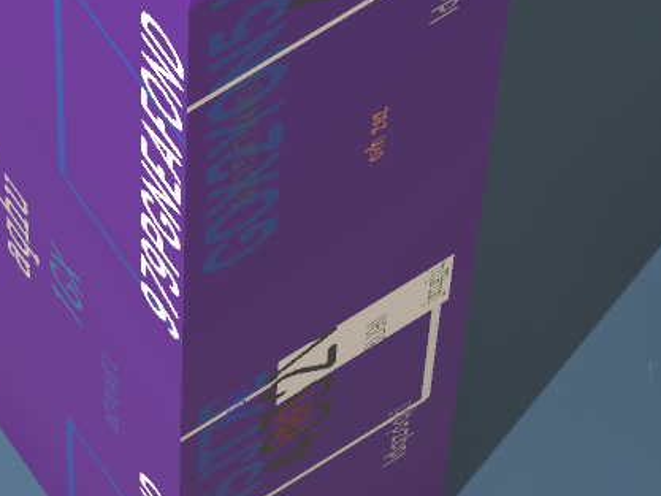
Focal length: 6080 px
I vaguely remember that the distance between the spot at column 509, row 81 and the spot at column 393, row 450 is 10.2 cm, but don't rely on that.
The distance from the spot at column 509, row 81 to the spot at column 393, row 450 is 10 cm.
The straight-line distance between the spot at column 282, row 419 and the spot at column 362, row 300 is 3.2 cm.
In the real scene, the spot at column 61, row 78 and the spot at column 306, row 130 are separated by 3.9 cm, point to point.
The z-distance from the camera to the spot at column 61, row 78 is 82.7 cm.
